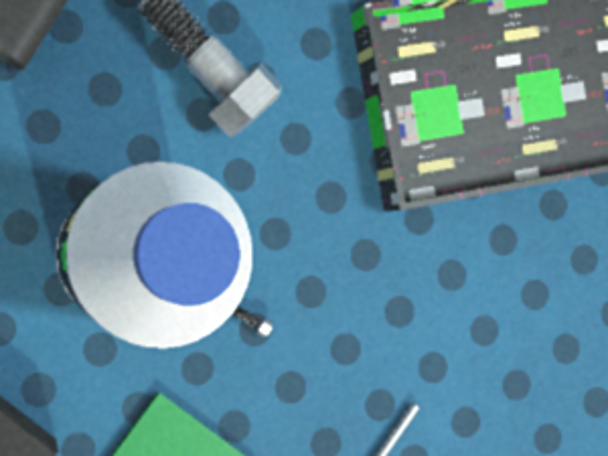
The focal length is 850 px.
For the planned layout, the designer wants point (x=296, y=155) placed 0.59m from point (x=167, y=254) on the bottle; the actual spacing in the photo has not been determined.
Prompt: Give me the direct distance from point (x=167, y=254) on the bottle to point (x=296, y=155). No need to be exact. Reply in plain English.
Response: roughly 0.2m

